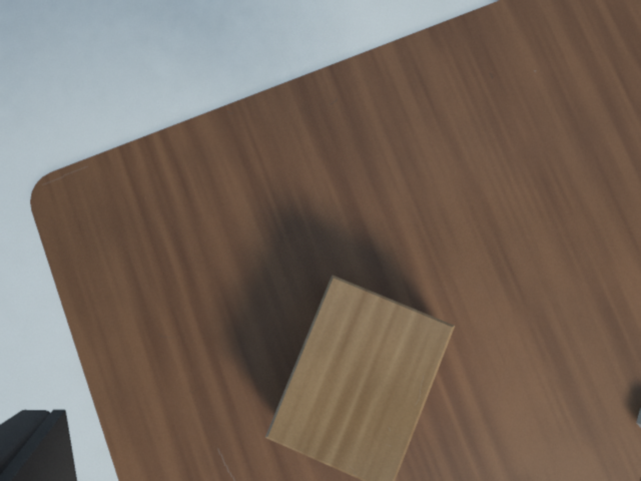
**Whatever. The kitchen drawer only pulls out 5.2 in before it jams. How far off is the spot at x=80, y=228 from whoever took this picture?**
8.8 in

